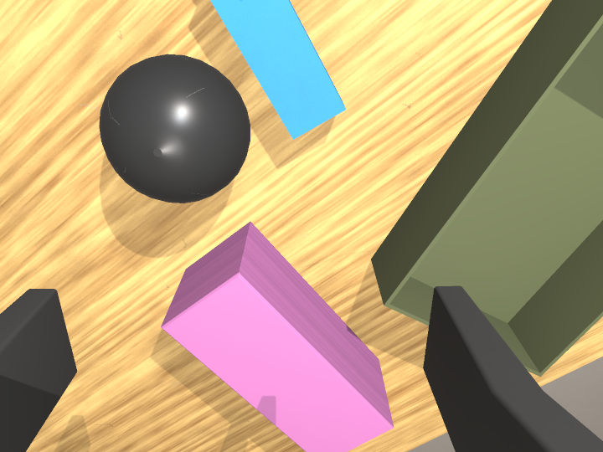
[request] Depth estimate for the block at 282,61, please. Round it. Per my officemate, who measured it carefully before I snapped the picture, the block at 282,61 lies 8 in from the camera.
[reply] The block at 282,61 has a depth from the camera of 8 in.
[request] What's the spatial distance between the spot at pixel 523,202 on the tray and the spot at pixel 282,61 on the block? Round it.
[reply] The direct distance between the spot at pixel 523,202 on the tray and the spot at pixel 282,61 on the block works out to 6 in.
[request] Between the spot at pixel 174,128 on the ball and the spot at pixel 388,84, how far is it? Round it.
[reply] The spot at pixel 174,128 on the ball and the spot at pixel 388,84 are 5 in apart.
